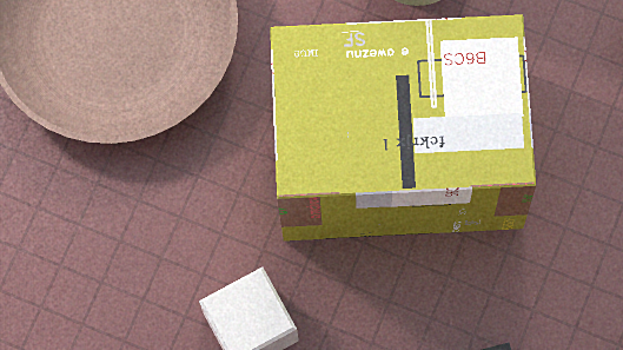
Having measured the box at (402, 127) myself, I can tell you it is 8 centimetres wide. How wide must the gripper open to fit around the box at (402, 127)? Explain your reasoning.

Actual size ≈ 8.0 cm (given)
No estimate is needed, so the answer is 8.0 cm.
